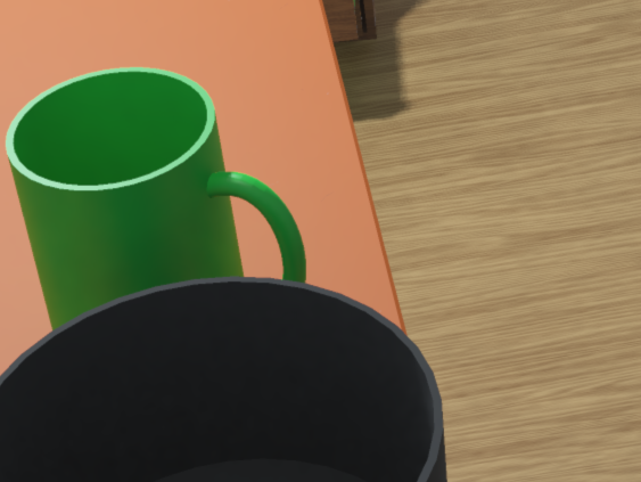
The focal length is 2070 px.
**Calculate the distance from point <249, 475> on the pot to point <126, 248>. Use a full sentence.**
A straight line from point <249, 475> on the pot to point <126, 248> would be 10.3 cm long.

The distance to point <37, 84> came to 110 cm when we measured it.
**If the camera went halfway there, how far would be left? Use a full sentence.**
That comes to 55 cm.

